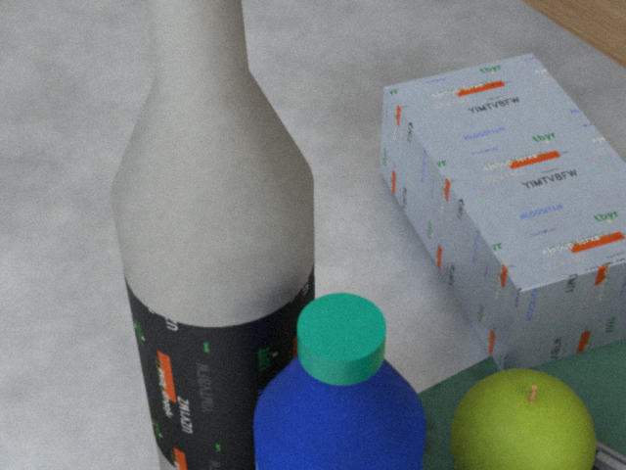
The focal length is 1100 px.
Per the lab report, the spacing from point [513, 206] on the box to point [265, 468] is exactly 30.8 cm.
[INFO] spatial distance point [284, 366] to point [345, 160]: 36.9 cm.
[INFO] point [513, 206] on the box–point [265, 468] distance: 30.8 cm.
